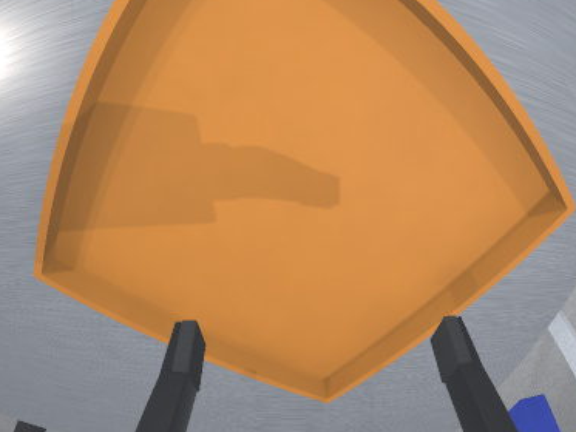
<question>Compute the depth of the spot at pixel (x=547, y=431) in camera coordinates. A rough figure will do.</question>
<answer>around 138 cm</answer>
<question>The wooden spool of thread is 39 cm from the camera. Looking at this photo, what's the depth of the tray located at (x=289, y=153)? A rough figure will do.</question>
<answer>around 18 cm</answer>
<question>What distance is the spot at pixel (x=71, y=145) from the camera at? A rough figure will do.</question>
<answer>around 16 cm</answer>
